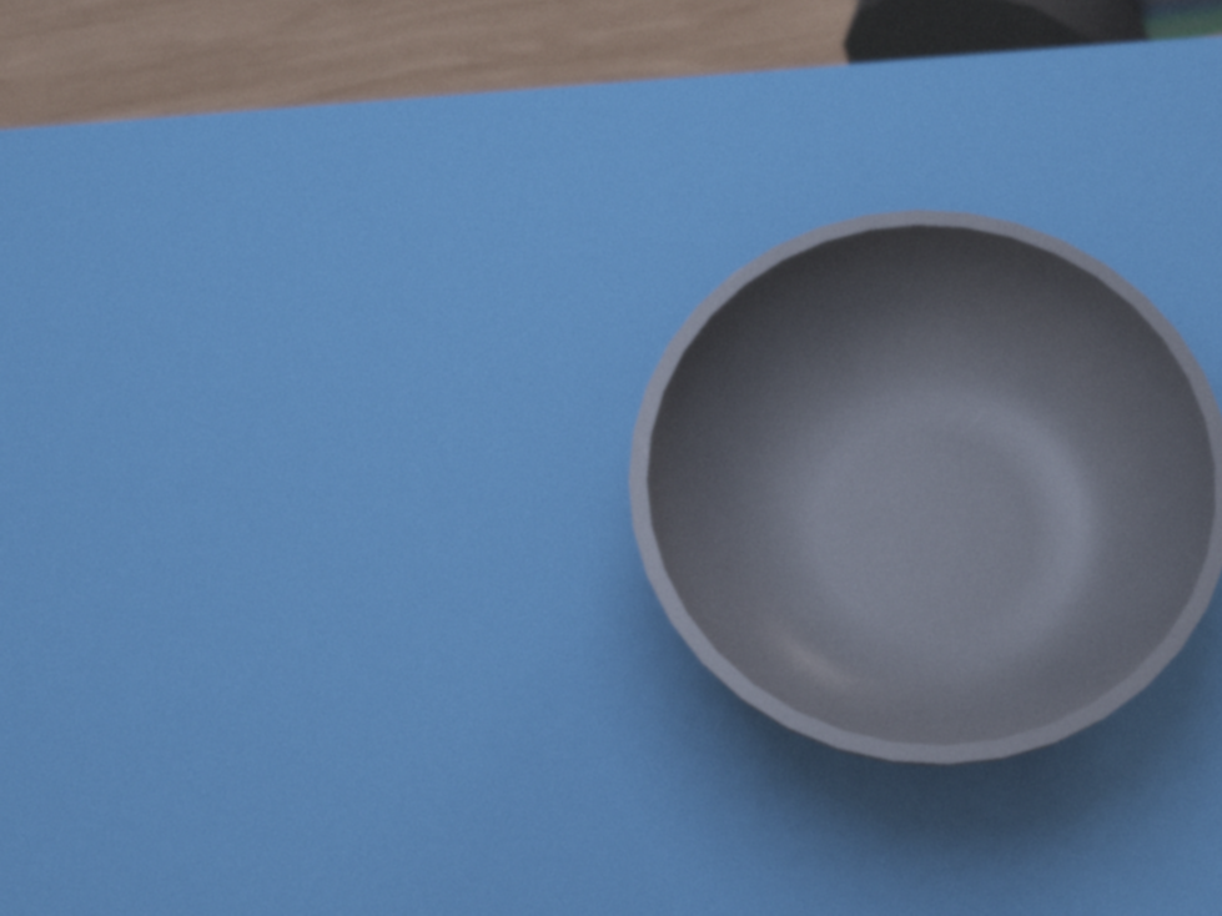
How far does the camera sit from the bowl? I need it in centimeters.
44.6 cm from the camera.

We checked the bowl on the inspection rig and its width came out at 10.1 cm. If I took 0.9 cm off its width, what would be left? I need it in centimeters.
It works out to 9.2 cm.

